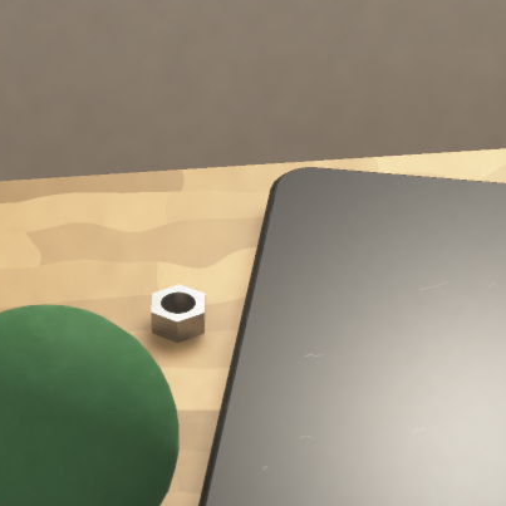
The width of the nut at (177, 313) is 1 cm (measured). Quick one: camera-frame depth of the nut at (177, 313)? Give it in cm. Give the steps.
Actual size ≈ 1.0 cm, as given
Opposite edges: (151, 313), (204, 313)
Size in the image = 204 − 151 = 53 px
Focal length ≈ 2450 px
Distance from the camera = focal length × actual size ÷ size in the image = 2450 × 1.0 ÷ 53 = 46.2 cm
